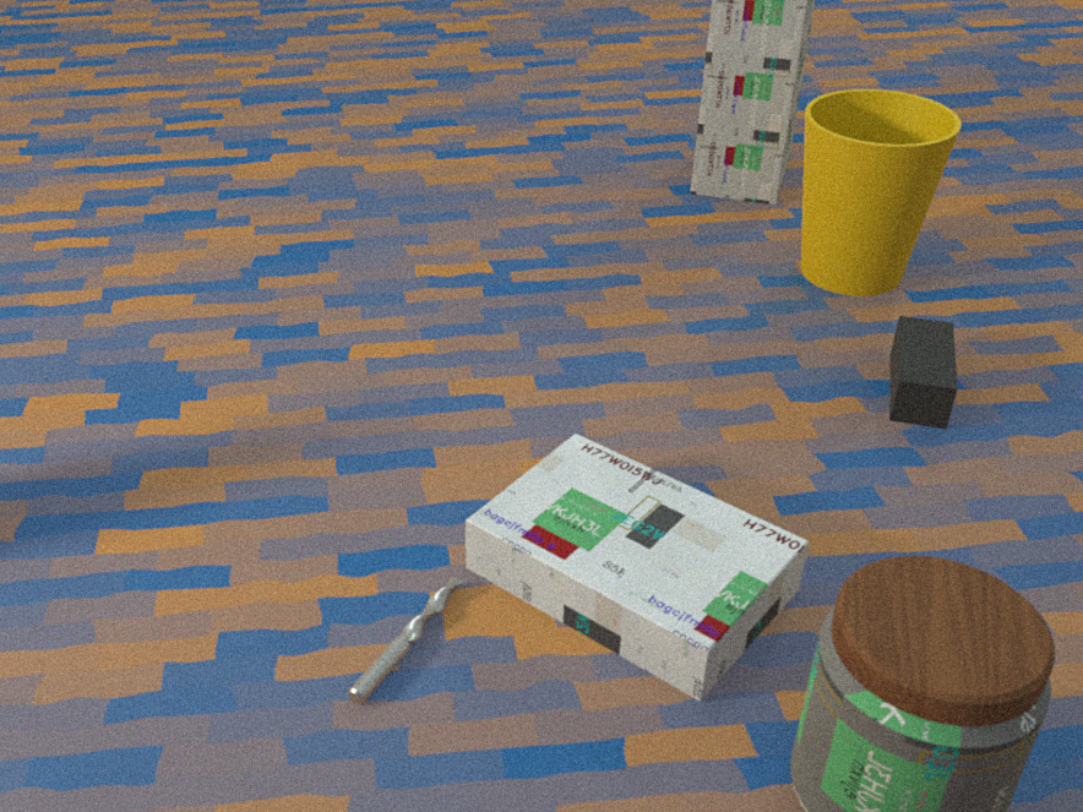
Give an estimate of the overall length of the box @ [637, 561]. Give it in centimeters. 13
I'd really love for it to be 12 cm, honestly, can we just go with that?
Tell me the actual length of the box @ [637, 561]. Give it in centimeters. 13
